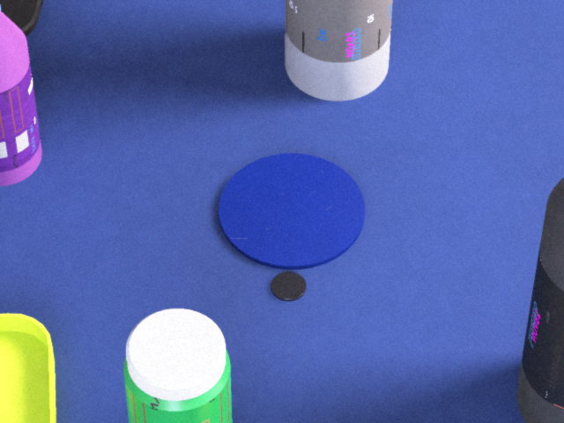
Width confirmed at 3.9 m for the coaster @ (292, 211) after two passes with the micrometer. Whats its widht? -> I think there's been a mix-up: it looks like 3.9 inches, not 3.9 m.
